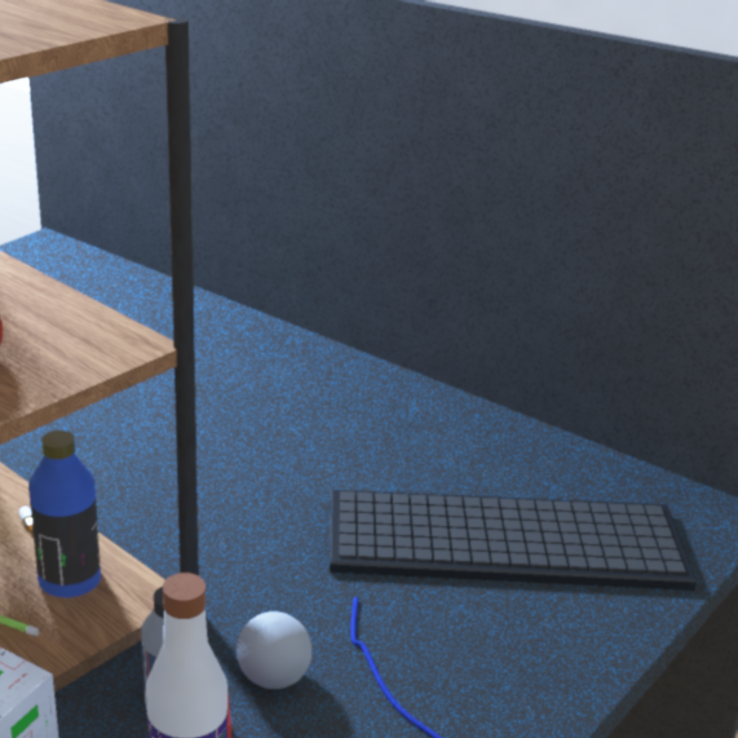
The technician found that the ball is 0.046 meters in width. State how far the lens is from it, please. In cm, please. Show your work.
True size: about 4.6 cm (your figure)
Edge pixels: (237, 650), (310, 650)
Apparent size = 310 - 237 = 73 px
Focal length: about 1240 px
Depth = focal length * true size / apparent size = 1240 * 4.6 / 73 = 78.1 cm
